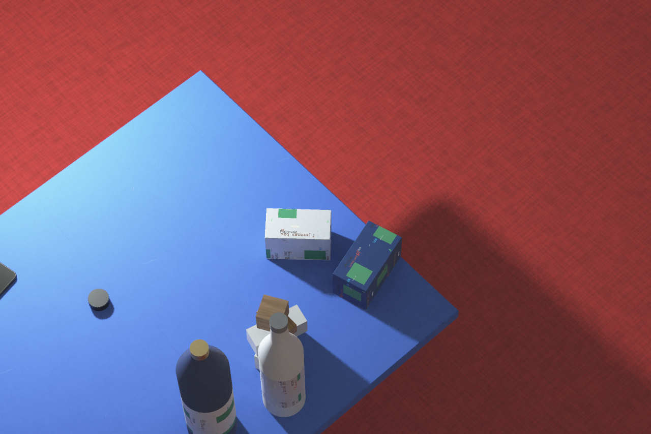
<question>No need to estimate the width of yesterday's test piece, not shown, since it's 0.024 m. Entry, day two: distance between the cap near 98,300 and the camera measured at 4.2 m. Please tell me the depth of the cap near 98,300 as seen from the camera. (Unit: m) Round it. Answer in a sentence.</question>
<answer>The camera is separated from the cap near 98,300 by 4.2 m.</answer>
